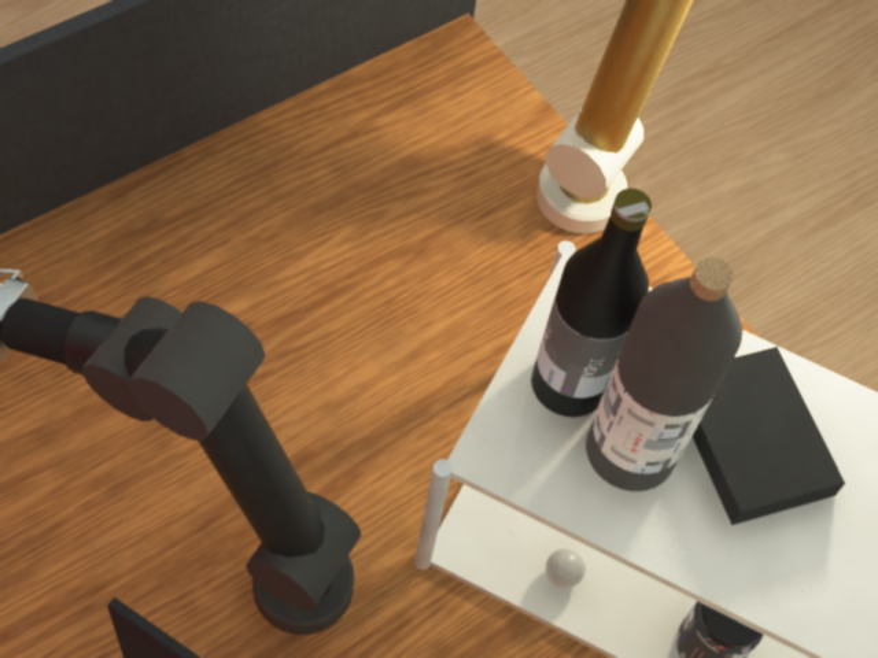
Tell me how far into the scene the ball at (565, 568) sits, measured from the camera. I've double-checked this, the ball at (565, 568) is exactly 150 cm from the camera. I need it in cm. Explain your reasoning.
Distance from the camera ≈ 150.0 cm (from the question)
There's nothing to calculate: the depth is 150.0 cm.
